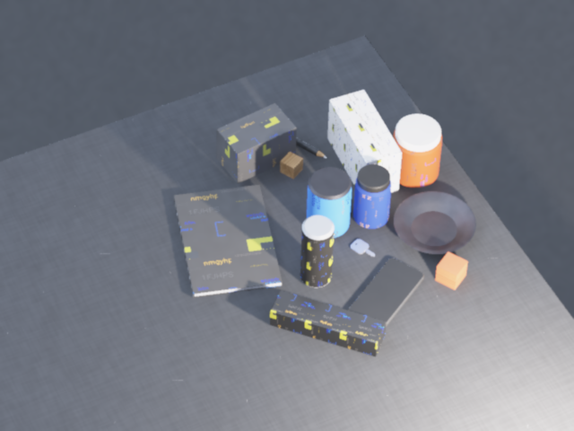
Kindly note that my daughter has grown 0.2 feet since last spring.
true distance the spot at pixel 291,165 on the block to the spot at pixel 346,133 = 0.4 feet
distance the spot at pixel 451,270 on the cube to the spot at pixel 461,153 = 3.8 feet
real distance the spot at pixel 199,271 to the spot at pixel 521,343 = 1.8 feet
